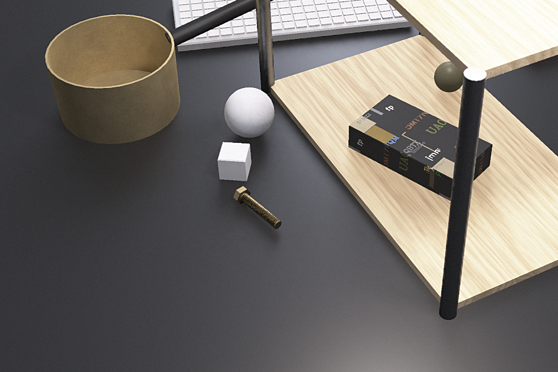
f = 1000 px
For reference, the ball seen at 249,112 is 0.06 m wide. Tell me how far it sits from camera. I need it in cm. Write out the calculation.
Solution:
Real size = 6.0 cm, as given
Endpoints: (224, 112), (274, 112)
Apparent size = 274 - 224 = 50 px
Depth = focal length * real size / apparent size = 1000 * 6.0 / 50 = 120.0 cm
